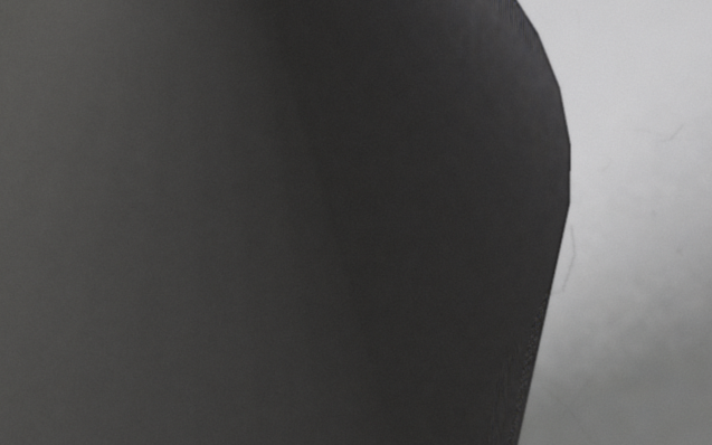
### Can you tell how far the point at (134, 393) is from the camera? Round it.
0.29 m

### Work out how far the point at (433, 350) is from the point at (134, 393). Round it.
0.03 m

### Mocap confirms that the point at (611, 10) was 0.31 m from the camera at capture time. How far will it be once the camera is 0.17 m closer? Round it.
0.14 m

